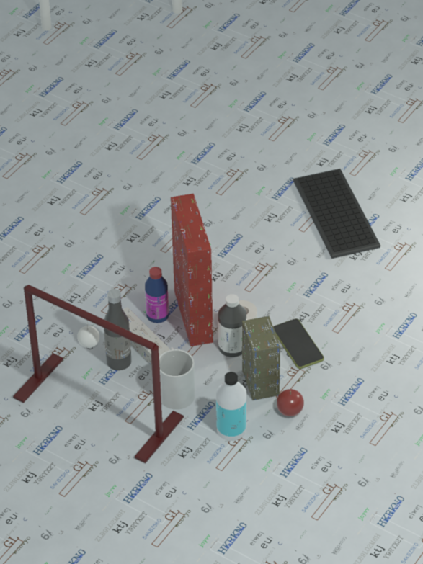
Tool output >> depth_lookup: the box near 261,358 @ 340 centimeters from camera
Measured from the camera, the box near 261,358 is 340 centimeters away.
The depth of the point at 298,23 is 429 centimeters.
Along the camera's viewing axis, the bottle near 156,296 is 357 centimeters out.
